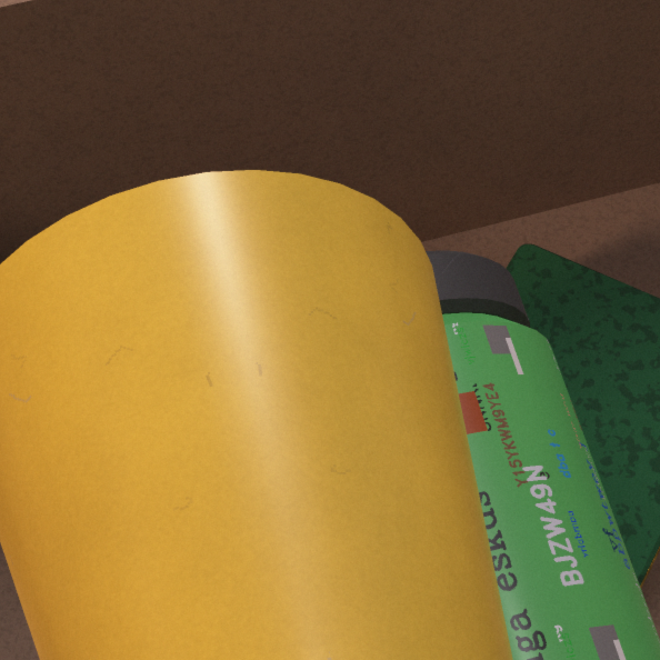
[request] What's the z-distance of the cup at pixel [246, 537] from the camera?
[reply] It's roughly 18.7 centimetres from the lens.
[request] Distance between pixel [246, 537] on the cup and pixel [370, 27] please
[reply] Around 17 centimetres.
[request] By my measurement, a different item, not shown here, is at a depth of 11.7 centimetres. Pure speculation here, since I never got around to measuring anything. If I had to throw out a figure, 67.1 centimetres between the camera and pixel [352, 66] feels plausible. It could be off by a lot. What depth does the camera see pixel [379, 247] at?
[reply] Roughly 22.5 centimetres from the viewpoint.
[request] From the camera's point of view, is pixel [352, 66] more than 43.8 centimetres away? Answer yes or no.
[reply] No.
